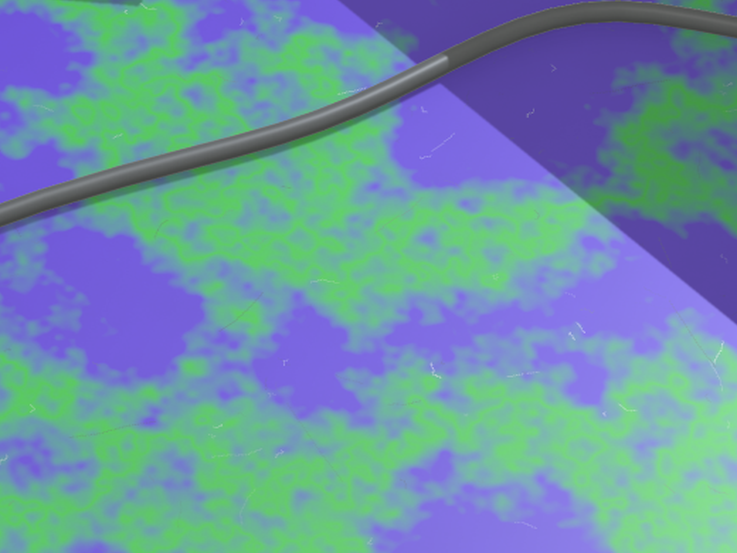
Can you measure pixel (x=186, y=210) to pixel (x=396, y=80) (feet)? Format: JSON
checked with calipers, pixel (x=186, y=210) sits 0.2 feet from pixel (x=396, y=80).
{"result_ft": 0.2}

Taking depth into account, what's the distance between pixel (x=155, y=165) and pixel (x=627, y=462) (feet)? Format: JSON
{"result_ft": 0.4}

